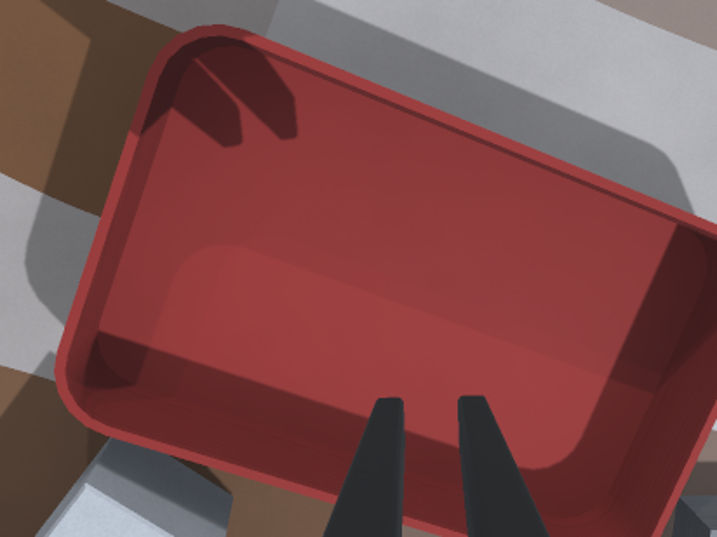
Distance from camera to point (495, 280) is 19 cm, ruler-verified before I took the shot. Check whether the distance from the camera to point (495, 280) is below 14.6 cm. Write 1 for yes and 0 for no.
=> 0
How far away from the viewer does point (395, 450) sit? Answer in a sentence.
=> The camera is 10.4 cm from point (395, 450).
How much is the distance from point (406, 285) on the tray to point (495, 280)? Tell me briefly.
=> 2.1 cm
